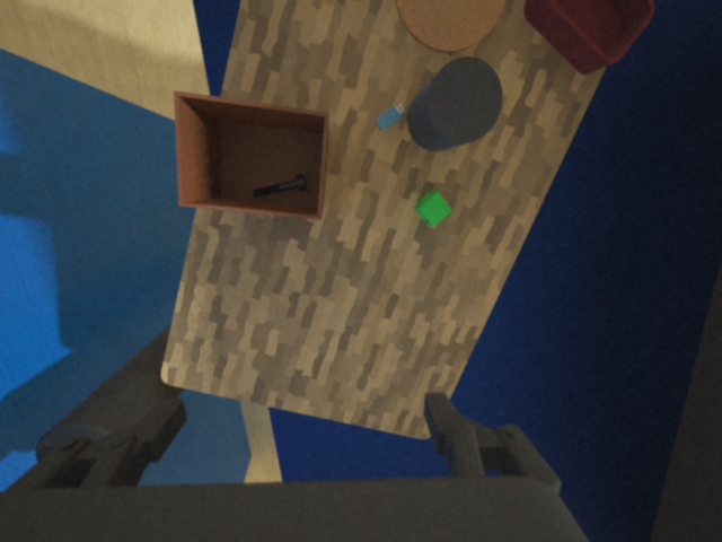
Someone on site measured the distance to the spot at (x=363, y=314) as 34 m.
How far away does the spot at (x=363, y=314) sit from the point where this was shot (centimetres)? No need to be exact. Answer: 34 m can't be right. It looks like about 34 cm.
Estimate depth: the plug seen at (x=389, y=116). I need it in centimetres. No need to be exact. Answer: 28 cm
